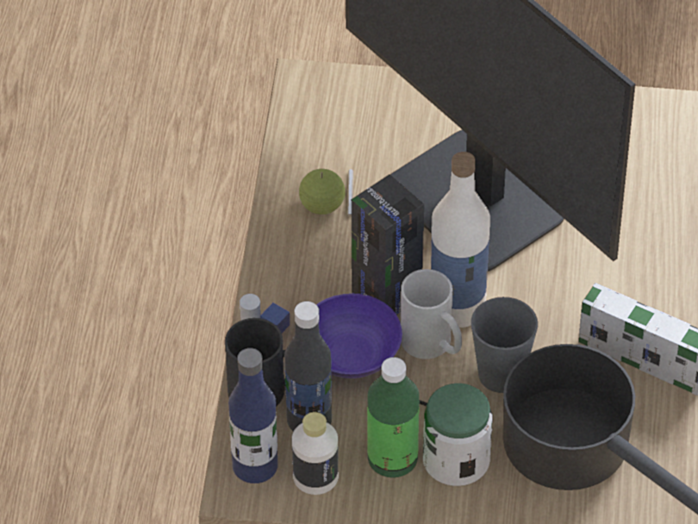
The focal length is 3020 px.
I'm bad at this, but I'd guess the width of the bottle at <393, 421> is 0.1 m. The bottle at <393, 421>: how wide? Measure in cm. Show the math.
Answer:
Depth ≈ 385.6 cm
Endpoints: (368, 417), (418, 417)
Size in the image = 418 - 368 = 50 px
Actual size = depth · size in the image / focal length = 385.6 · 50 / 3020 = 6.4 cm
